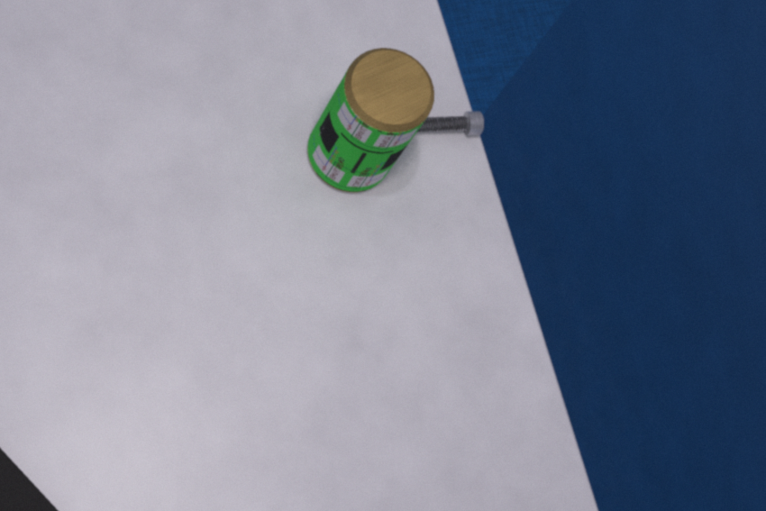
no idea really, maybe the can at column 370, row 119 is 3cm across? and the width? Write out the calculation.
Depth ≈ 128.6 cm
Edge pixels: (333, 95), (406, 145)
Apparent size = sqrt((406 - 333)^2 + (145 - 95)^2) = 88 px
Focal length ≈ 1800 px
Physical size = depth * apparent size / focal length = 128.6 * 88 / 1800 = 6.3 cm
